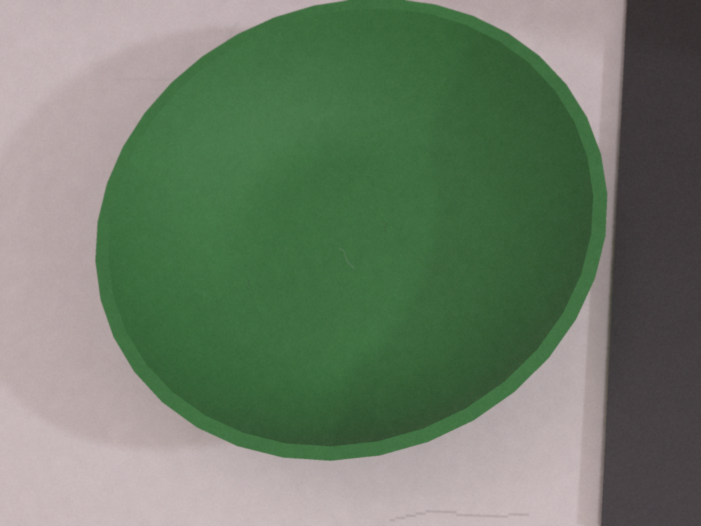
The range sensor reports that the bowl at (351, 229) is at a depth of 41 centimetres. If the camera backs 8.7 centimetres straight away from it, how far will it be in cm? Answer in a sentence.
That comes to 49.7 centimetres.
